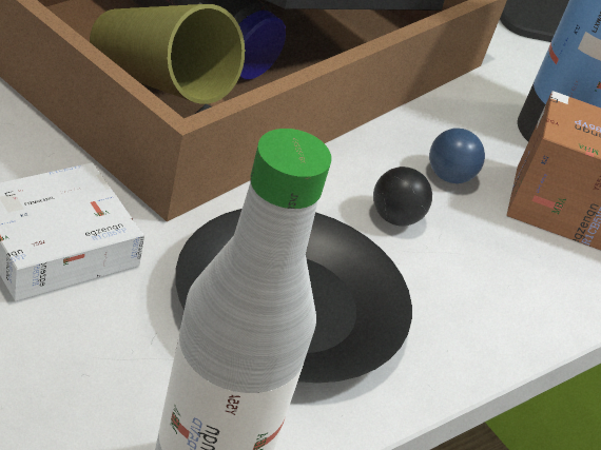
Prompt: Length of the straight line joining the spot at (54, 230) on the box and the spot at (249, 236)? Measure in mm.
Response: 246

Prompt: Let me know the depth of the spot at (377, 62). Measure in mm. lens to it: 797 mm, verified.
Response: 797

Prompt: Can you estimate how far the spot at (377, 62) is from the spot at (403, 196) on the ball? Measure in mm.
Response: 125

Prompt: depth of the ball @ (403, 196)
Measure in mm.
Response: 729

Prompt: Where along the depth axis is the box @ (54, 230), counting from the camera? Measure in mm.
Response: 641

